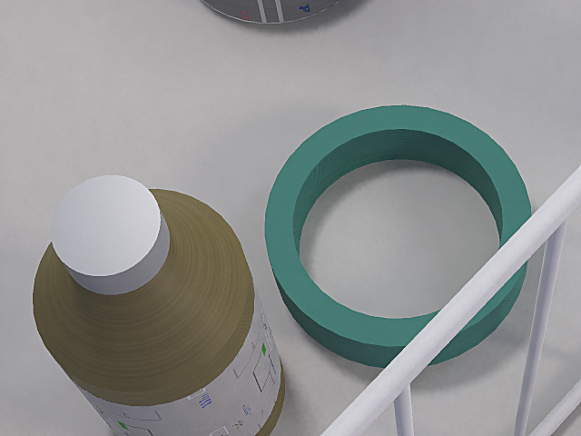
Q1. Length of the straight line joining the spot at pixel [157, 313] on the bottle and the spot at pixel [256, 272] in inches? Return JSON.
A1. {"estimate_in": 5.2}

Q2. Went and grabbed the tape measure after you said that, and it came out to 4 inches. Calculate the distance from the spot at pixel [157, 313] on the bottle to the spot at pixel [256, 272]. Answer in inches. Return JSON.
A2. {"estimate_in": 4}

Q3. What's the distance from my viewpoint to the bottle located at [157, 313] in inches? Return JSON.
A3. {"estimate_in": 10.7}

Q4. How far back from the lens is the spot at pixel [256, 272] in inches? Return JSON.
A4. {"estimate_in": 14.6}

